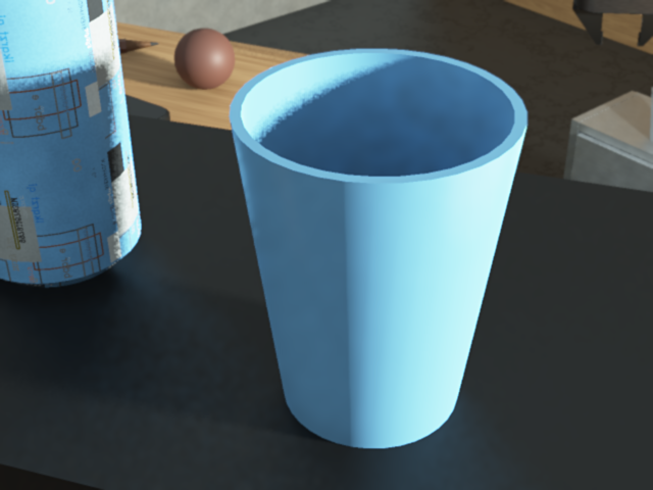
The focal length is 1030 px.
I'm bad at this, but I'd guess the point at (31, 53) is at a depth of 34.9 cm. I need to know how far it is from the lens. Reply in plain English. The depth is 30.6 cm.
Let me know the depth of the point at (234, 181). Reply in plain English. 41.9 cm, roughly.
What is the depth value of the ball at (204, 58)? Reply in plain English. Somewhere near 65.8 cm.
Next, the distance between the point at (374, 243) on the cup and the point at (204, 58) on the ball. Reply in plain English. Straight line: 44 cm.
